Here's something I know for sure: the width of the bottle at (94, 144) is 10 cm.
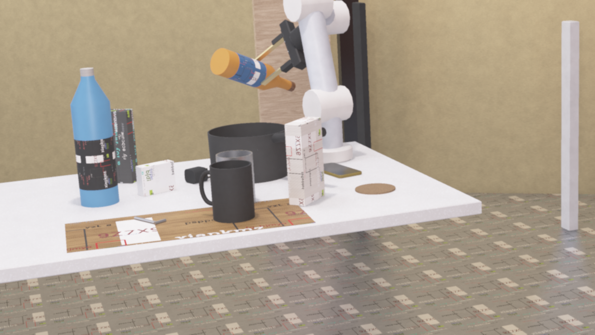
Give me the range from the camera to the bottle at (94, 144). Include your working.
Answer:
Actual size = 10.0 cm (given)
Edge pixels: (74, 139), (113, 135)
Apparent size = sqrt((113 - 74)**2 + (139 - 135)**2) = 39 px
Focal length ~ 1000 px
Distance = focal length * actual size / apparent size = 1000 * 10.0 / 39 = 256.4 cm
